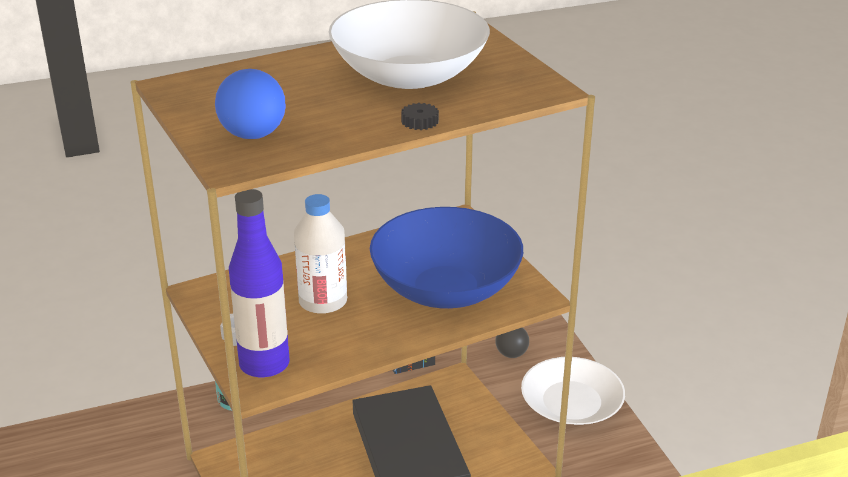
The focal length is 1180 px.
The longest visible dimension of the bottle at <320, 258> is 0.16 m.
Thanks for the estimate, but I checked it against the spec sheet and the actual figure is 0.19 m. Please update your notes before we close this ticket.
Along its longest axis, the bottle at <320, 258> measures 0.19 m.
